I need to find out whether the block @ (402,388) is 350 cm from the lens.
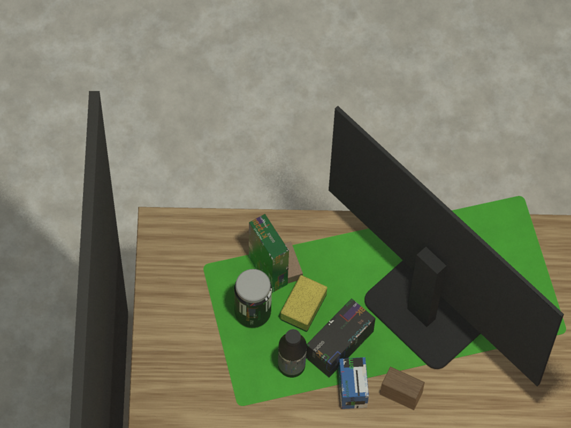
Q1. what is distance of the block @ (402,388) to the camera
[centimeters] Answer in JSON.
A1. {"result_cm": 431}

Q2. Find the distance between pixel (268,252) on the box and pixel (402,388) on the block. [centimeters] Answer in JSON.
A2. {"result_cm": 37}

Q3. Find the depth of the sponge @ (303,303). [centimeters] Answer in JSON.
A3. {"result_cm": 441}

